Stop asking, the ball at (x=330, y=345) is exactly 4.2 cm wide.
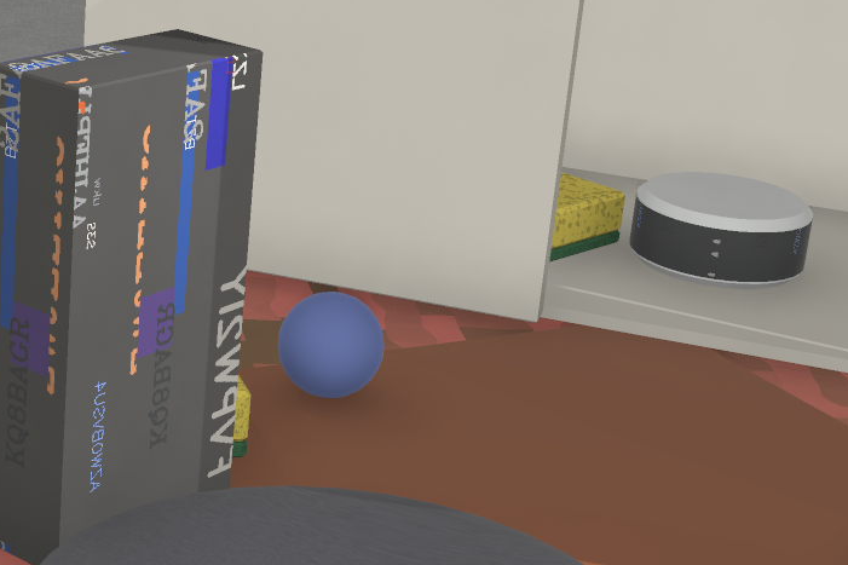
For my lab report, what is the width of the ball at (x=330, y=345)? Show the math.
Actual size ≈ 4.2 cm (as stated)
There's nothing to calculate: the width is 4.2 cm.
